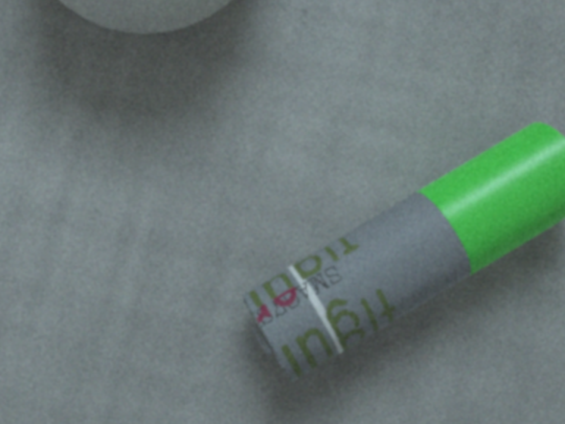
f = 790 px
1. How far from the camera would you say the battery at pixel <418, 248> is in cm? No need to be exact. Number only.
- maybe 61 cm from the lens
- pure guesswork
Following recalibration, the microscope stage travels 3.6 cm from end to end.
14
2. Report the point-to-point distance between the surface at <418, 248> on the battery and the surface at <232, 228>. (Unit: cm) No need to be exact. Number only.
4
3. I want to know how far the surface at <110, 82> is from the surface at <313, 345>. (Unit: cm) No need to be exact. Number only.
7
